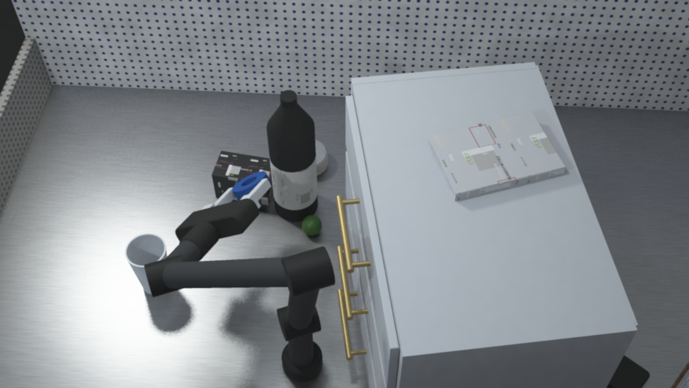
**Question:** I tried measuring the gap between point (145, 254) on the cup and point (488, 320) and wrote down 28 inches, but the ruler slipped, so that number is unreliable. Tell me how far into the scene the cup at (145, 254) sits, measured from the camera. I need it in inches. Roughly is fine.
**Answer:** About 62 inches

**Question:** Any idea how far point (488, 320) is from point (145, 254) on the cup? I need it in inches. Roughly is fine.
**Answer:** About 29 inches

